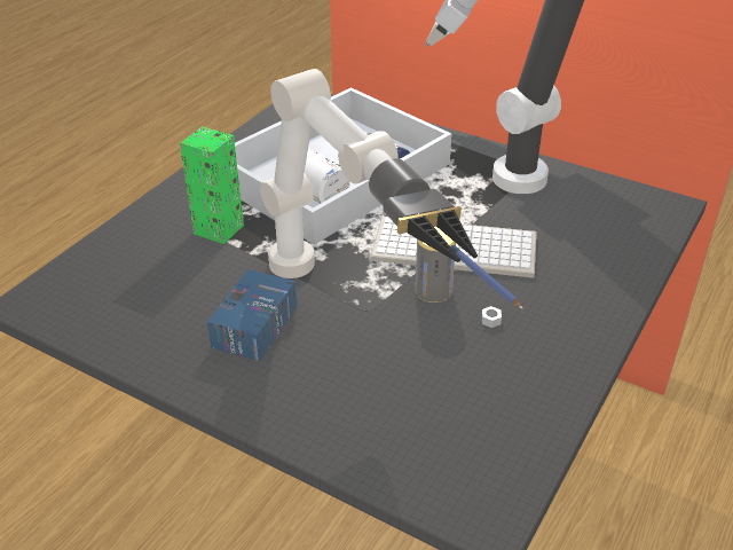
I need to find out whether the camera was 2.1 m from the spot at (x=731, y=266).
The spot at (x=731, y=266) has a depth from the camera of 2.8 m.
